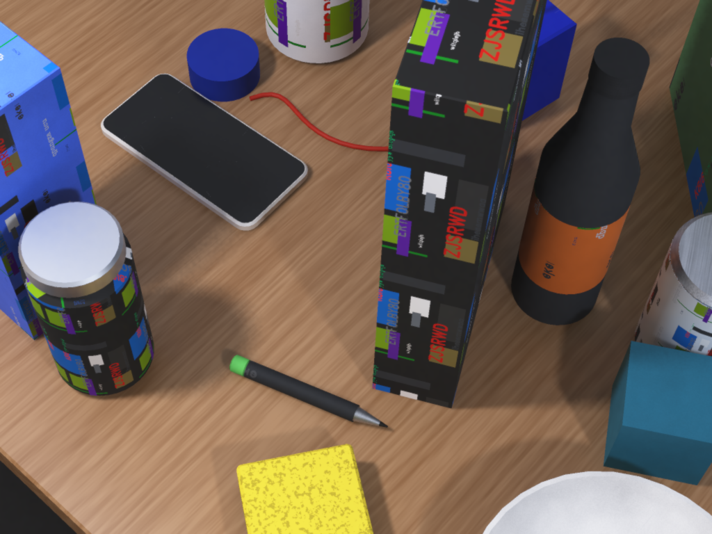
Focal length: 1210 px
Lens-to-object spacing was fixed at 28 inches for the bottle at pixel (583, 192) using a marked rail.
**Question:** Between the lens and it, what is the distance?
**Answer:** 28 inches

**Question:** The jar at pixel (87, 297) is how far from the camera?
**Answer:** 27.4 inches

